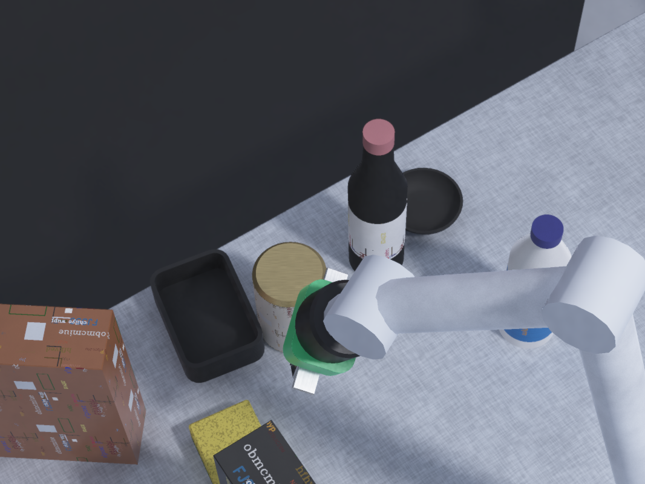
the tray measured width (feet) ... 0.3
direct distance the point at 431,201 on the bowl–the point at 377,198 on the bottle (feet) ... 0.6
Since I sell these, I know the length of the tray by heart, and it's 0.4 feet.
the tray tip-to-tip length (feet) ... 0.4
